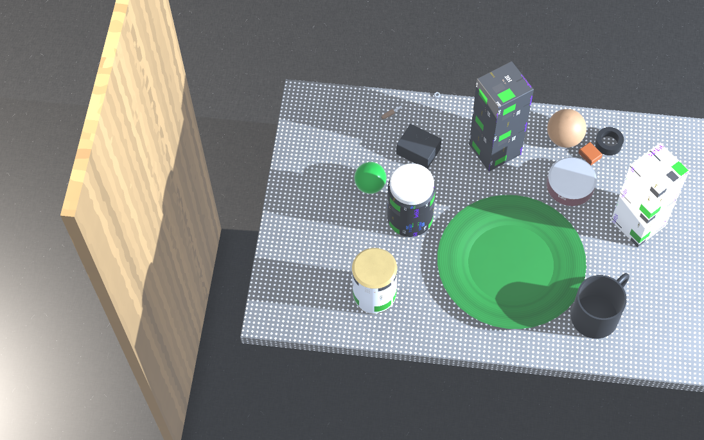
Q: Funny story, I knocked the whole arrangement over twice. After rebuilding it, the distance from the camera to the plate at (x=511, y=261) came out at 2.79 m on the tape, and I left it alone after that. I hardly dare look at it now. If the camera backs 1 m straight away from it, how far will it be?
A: That would be 3.79 m.
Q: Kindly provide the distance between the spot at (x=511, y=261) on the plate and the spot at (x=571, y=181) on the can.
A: Straight line: 0.23 m.
